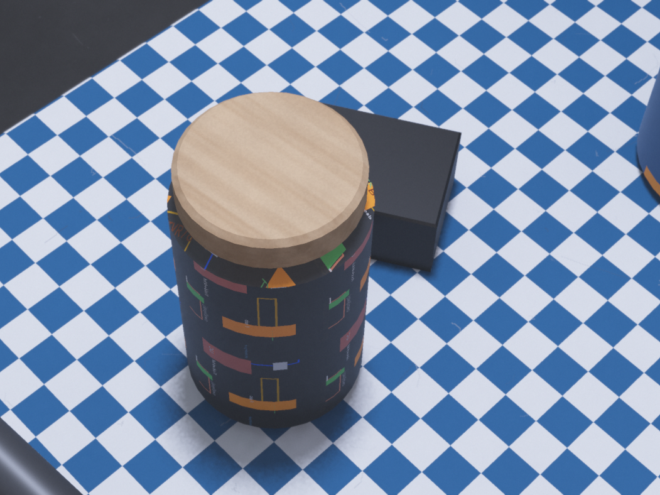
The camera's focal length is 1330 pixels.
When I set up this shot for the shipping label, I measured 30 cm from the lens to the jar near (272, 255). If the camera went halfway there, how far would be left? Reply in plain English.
It works out to 15 cm.

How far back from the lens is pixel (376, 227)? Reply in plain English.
38.9 cm.

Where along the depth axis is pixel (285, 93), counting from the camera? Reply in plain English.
It's 32.1 cm away.

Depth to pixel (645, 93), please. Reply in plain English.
It's 44.4 cm away.

